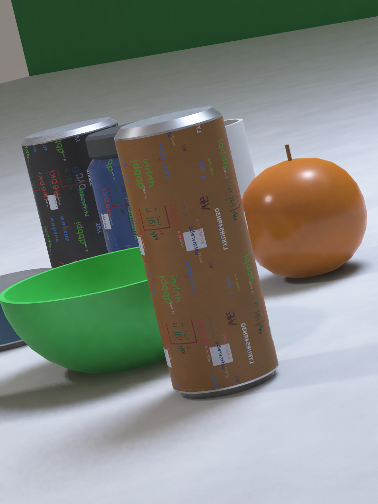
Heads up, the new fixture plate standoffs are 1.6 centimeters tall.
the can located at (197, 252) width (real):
5.2 centimeters
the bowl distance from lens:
81.7 centimeters
